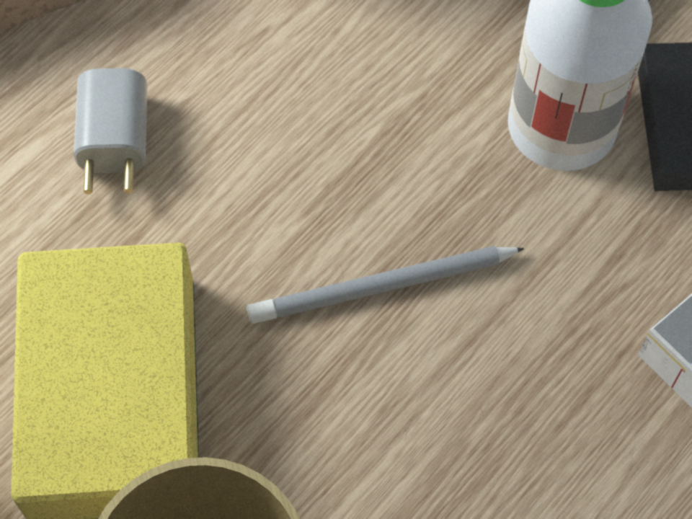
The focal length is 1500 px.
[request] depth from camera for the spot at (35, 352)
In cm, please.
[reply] 63.9 cm
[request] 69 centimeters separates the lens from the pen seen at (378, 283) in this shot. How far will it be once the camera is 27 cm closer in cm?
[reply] 42 cm
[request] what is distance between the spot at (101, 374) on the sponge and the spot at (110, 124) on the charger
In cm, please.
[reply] 13.2 cm
